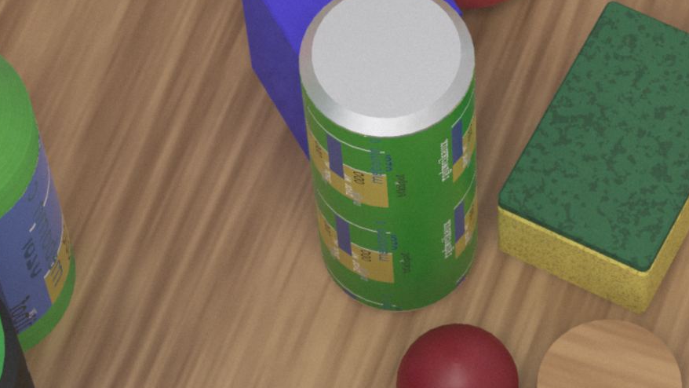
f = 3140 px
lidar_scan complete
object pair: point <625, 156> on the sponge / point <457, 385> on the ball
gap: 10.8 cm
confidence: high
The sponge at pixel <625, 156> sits 113.9 cm from the camera.
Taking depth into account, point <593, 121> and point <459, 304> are 8.5 cm apart.
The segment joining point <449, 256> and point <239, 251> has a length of 9 cm.
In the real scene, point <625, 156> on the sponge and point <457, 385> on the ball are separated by 10.8 cm, point to point.
